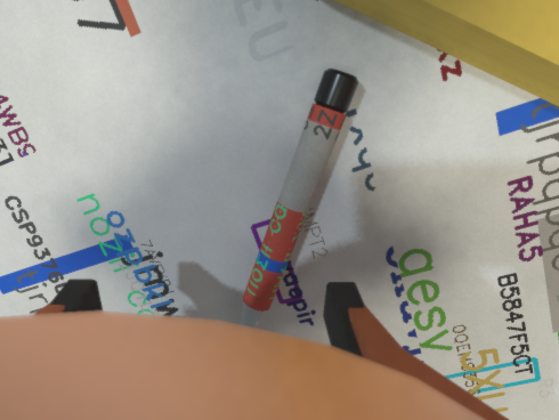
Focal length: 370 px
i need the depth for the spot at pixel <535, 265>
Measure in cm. Around 11.7 centimeters.
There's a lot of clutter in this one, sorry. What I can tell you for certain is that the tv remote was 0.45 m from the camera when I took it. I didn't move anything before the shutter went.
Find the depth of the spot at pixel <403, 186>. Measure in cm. Around 11 centimeters.
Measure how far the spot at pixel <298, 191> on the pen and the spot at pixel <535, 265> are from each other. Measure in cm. Around 7.7 centimeters.
